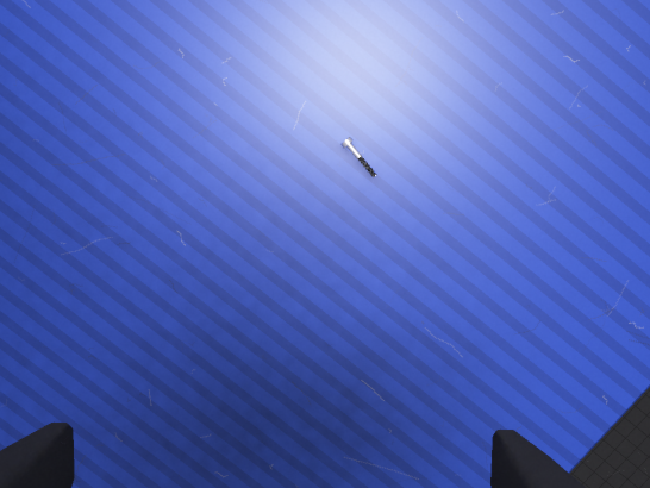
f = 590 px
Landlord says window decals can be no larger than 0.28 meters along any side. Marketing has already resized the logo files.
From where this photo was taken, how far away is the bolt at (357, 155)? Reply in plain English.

Depth: 0.274 meters.

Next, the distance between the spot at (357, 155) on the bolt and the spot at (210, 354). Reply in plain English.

Estimated: 0.121 meters.

